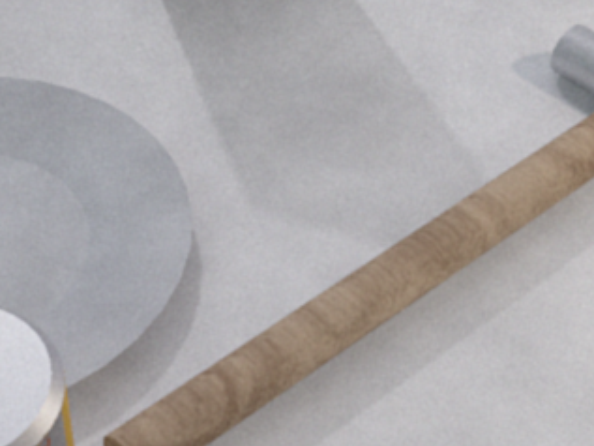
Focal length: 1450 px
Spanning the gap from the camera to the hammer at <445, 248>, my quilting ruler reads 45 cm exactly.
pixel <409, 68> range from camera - 54.1 cm
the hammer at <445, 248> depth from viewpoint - 45 cm
